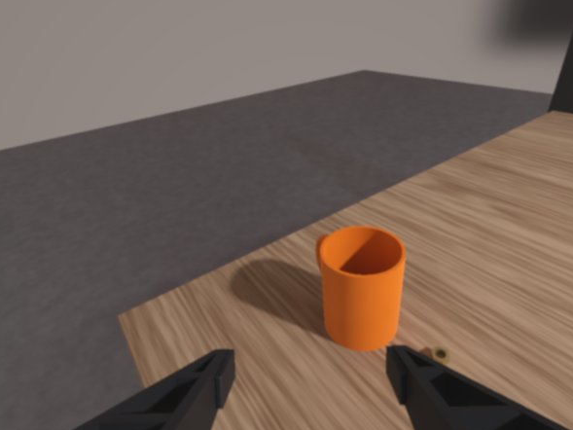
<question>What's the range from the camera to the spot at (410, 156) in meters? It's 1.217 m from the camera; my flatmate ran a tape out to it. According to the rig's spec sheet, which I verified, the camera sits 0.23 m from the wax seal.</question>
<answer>1.217 m</answer>
